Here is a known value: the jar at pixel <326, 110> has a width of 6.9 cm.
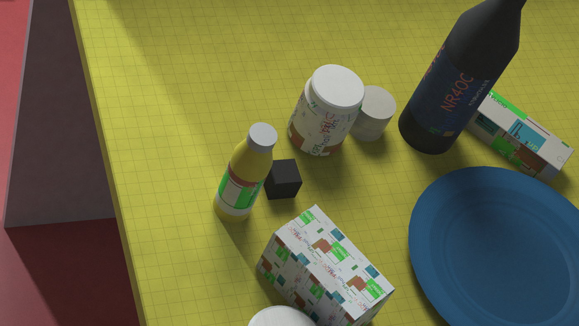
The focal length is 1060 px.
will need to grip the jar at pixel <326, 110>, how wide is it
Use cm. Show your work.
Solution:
Actual size = 6.9 cm (as stated)
There's nothing to calculate: the width is 6.9 cm.
